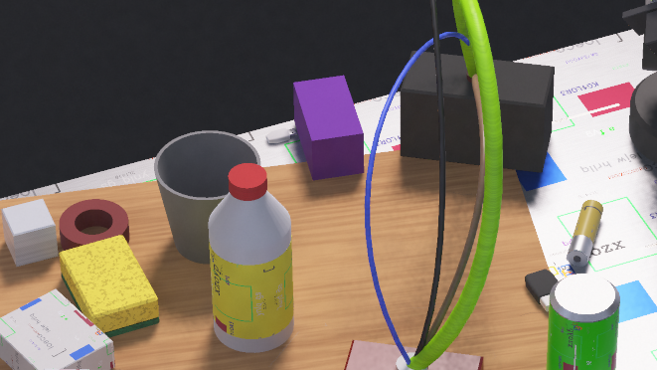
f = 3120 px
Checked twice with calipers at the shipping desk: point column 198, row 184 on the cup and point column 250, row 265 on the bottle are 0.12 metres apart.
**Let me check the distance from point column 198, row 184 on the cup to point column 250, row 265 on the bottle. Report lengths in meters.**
0.12 metres

